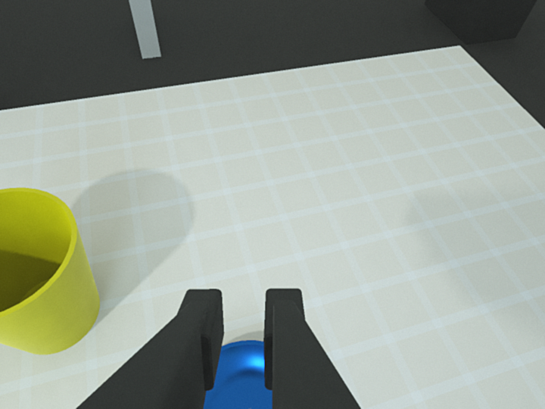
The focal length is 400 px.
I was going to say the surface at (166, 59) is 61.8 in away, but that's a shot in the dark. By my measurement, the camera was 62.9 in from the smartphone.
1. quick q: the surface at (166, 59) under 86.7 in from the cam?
yes
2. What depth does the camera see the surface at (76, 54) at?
~71 in
